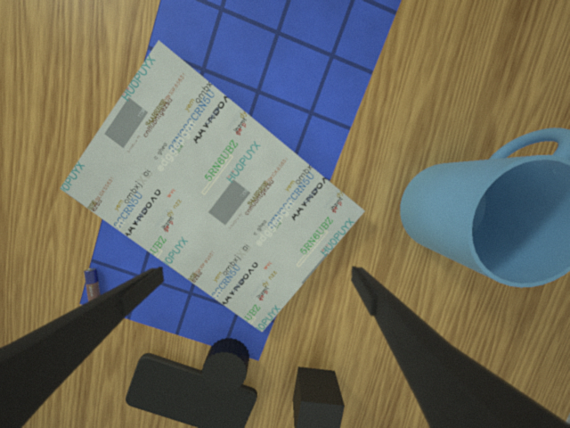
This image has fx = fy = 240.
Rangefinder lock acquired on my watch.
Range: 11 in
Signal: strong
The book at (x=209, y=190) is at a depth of 9 in.
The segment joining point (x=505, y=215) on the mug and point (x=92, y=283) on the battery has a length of 16 in.
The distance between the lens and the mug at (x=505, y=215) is 9 in.
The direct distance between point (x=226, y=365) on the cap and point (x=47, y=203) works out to 10 in.
